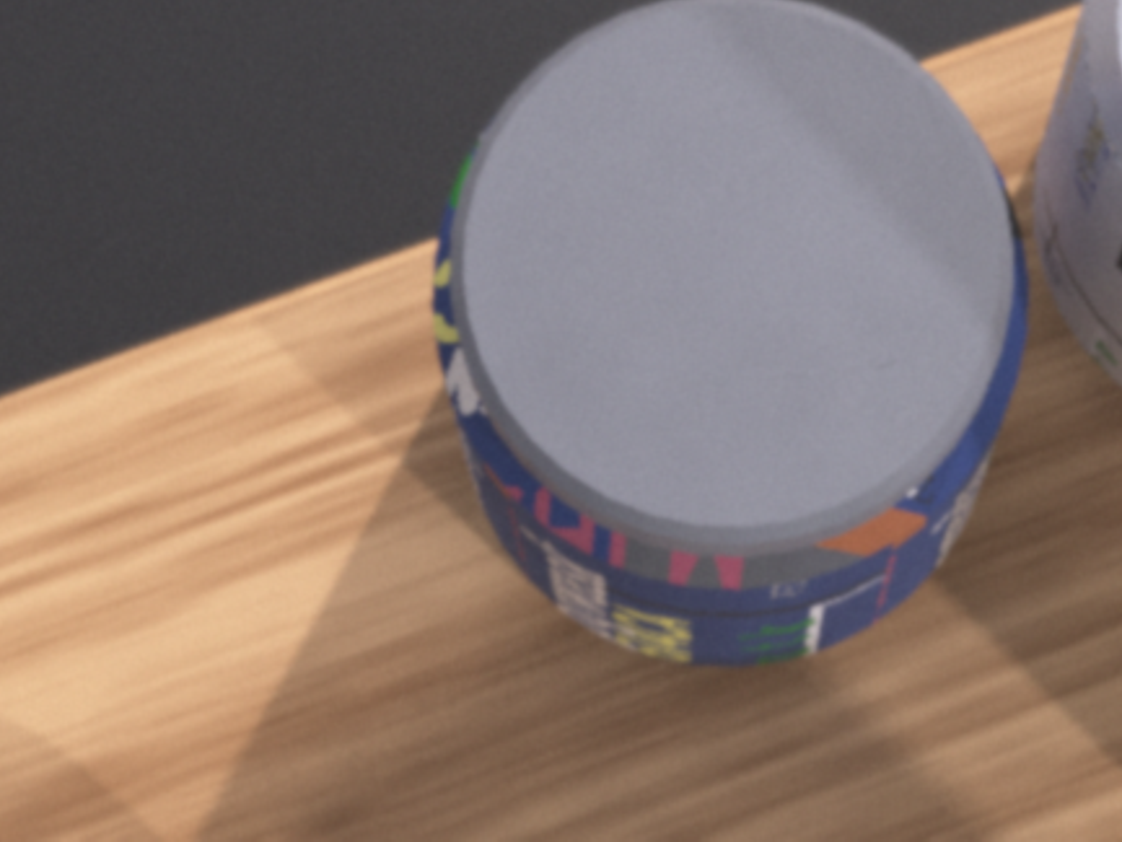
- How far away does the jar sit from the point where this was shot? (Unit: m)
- 0.619 metres
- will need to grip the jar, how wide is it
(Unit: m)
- 0.081 metres
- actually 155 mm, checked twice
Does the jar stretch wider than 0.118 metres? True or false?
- True
